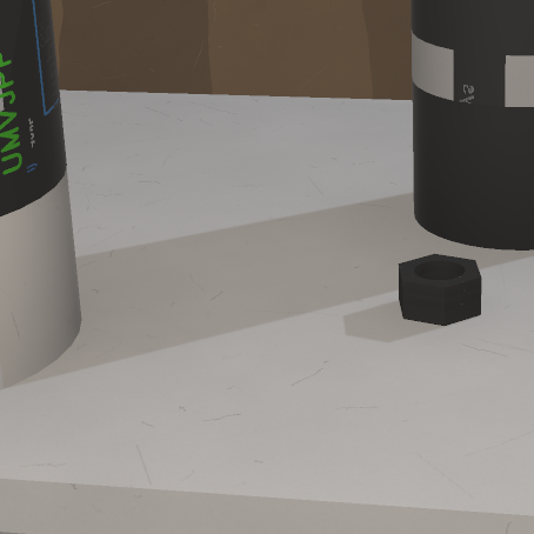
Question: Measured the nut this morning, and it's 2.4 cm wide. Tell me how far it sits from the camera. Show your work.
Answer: Actual size = 2.4 cm (your figure)
Edges: (399, 289), (480, 289)
Size in the image = 480 - 399 = 81 px
Focal length ~ 1630 px
Depth = focal length * actual size / size in the image = 1630 * 2.4 / 81 = 48.3 cm
